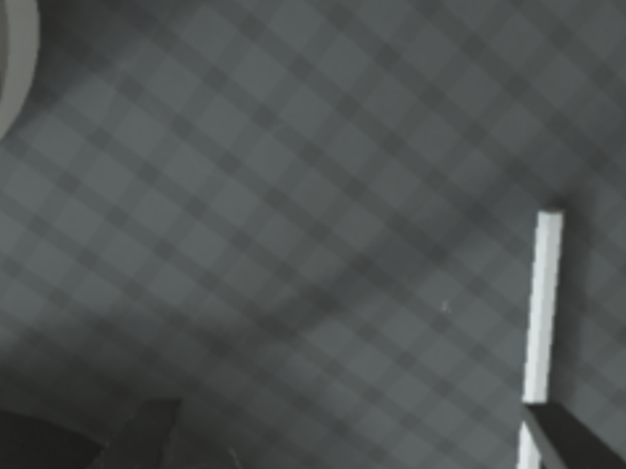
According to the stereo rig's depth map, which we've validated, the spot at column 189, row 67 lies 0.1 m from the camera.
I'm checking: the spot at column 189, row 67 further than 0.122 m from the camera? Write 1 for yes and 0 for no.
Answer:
0
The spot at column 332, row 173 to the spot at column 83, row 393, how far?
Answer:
about 0.052 m
